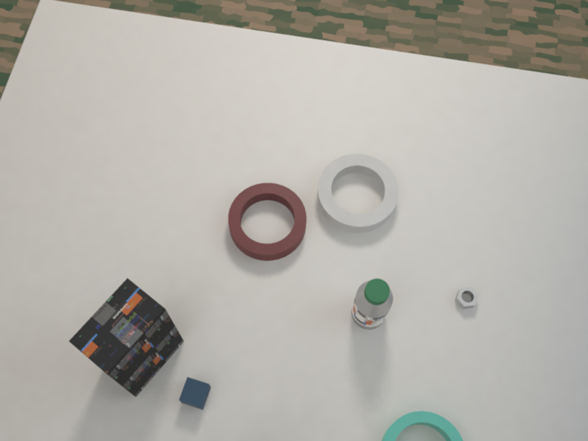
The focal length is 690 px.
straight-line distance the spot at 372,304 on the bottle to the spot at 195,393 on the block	24.6 centimeters
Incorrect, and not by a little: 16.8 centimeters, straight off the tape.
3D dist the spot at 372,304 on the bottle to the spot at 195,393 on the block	16.8 centimeters
